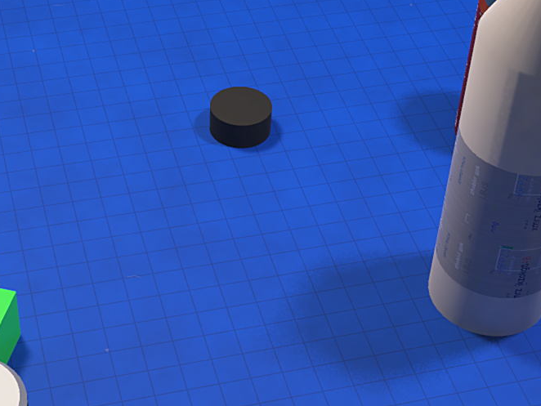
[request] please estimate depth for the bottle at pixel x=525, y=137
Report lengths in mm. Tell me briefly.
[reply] The range from the camera to the bottle at pixel x=525, y=137 is 825mm.
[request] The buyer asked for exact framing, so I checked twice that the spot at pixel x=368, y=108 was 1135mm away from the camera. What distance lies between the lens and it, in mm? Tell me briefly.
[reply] The distance from the camera to the spot at pixel x=368, y=108 is 1135mm.
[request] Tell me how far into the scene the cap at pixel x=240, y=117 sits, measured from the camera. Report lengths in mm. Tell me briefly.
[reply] The camera sees the cap at pixel x=240, y=117 at a depth of 1078mm.
